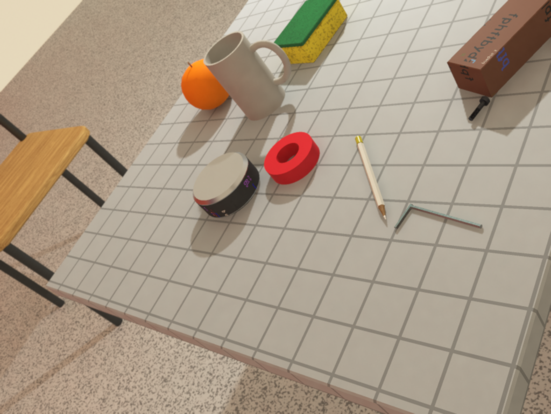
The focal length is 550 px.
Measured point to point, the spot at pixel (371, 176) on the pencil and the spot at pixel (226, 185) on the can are 182 mm apart.
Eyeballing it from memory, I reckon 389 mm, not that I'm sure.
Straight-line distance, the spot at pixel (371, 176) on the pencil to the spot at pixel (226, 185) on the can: 182 mm.
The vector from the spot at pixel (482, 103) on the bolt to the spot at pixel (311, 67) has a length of 308 mm.
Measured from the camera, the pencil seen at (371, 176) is 579 mm away.
